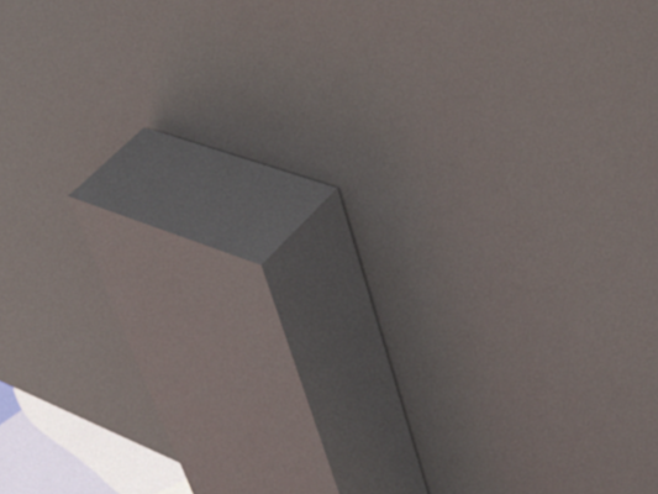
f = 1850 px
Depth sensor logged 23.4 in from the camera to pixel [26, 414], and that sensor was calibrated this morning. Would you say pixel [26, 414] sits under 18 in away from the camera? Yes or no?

No

